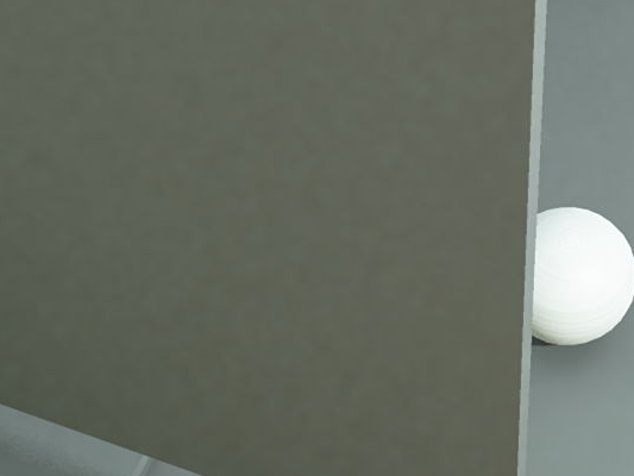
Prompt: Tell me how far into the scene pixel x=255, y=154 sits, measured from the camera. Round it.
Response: ~57 centimeters

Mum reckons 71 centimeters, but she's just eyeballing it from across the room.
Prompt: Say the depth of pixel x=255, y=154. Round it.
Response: ~57 centimeters

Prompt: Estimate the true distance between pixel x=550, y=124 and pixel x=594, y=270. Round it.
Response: ~12 centimeters

